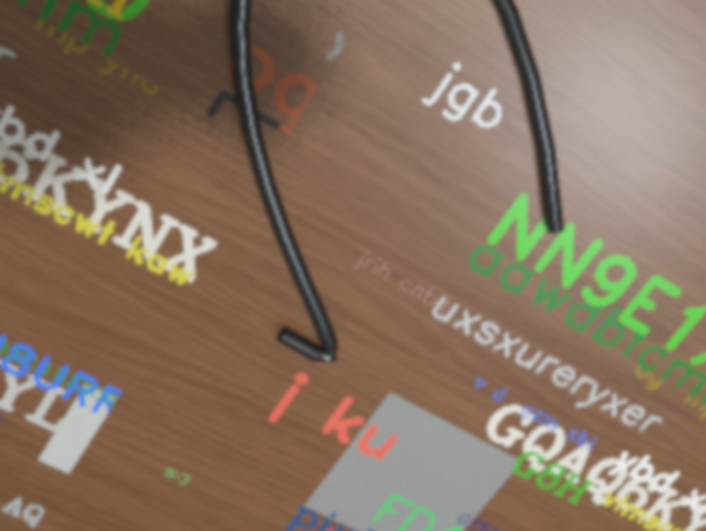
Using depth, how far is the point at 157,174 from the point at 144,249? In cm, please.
2.7 centimeters.
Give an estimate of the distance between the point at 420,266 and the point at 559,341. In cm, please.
5.9 centimeters.
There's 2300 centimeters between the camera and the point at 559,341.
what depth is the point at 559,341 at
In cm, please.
It looks closer to 41.7 centimeters, so I'd double-check that 2300 centimeters.
